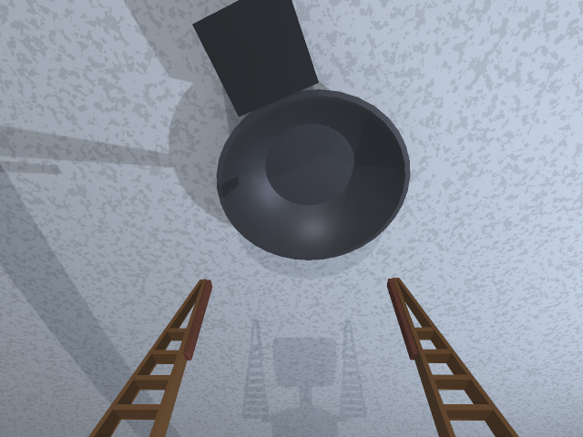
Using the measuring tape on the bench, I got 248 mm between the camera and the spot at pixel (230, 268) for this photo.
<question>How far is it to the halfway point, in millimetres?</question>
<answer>124 mm</answer>
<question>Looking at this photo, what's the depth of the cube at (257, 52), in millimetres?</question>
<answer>about 125 mm</answer>
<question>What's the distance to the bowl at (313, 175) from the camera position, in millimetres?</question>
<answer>about 196 mm</answer>
